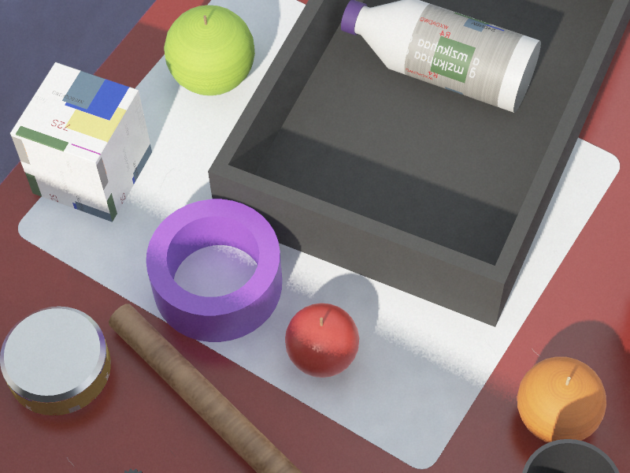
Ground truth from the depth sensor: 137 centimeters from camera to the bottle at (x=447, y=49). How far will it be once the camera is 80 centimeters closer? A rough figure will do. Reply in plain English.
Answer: Going by the figure you gave, it's 57 centimeters.
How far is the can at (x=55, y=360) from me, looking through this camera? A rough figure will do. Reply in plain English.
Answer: The distance between the lens and the can at (x=55, y=360) is 124 centimeters.
